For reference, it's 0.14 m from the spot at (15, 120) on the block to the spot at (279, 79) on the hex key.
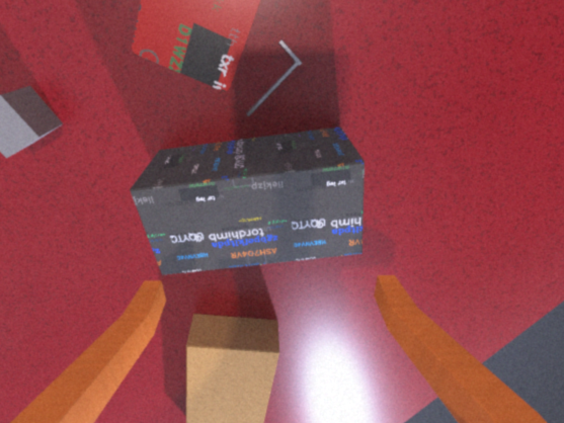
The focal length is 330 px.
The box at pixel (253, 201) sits 0.162 m from the camera.
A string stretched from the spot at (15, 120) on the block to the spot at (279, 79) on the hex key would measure 0.14 m.
